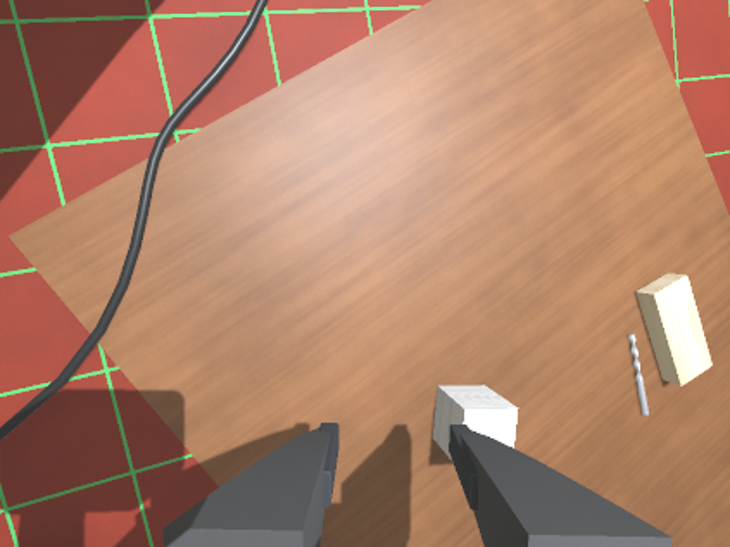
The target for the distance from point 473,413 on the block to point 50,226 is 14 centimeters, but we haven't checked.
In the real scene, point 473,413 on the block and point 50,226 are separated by 19 centimeters, point to point.
